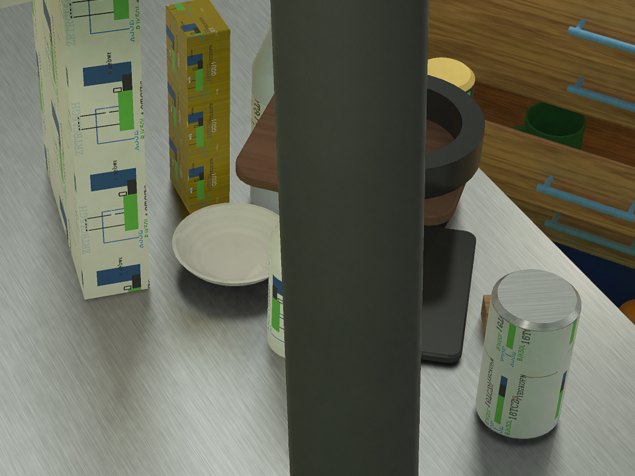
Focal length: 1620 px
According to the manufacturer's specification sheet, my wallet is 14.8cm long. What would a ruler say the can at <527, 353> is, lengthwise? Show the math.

Depth ≈ 120.9 cm
Edge pixels: (509, 436), (542, 270)
Size in pixels = √((542 - 509)² + (436 - 270)²) = 169 px
True size = depth × size in pixels / focal length = 120.9 × 169 / 1620 = 12.6 cm
